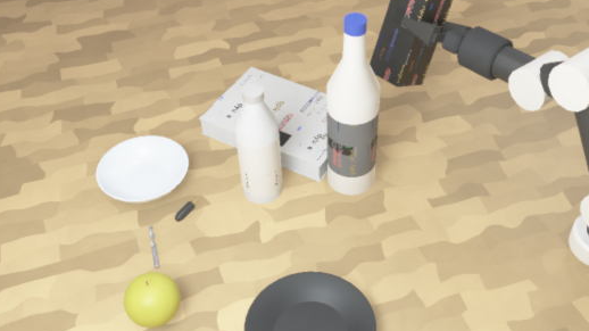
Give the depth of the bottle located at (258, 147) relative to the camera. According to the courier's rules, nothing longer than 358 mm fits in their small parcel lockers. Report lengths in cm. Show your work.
True size ≈ 6.0 cm
Opposite edges: (237, 145), (279, 141)
Apparent size = √((279 − 237)² + (145 − 141)²) = 42 px
Focal length ≈ 710 px
Distance from the camera = focal length × true size / apparent size = 710 × 6.0 / 42 = 101.4 cm
